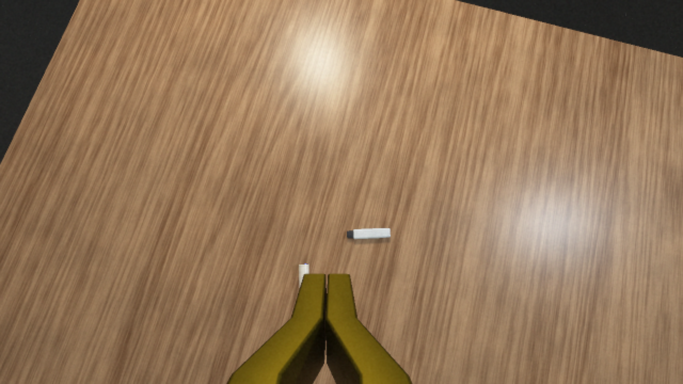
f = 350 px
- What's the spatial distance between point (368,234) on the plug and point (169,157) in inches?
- About 9.2 in.
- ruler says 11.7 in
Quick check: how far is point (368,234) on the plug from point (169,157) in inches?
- 11.7 in
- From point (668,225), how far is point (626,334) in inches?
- I get 6.5 in.
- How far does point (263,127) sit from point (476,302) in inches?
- Straight line: 14.9 in.
